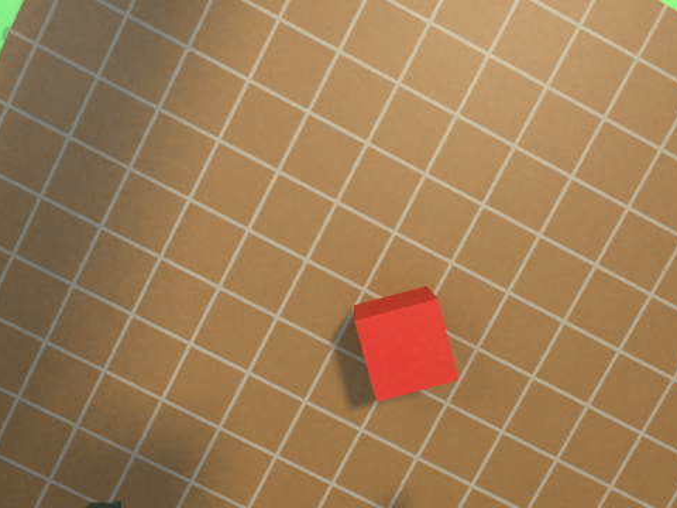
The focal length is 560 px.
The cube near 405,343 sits 200 millimetres from the camera.
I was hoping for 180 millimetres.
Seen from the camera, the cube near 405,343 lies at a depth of 200 millimetres.
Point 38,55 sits 224 millimetres from the camera.
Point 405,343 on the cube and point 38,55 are 181 millimetres apart.
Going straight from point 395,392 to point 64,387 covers 139 millimetres.
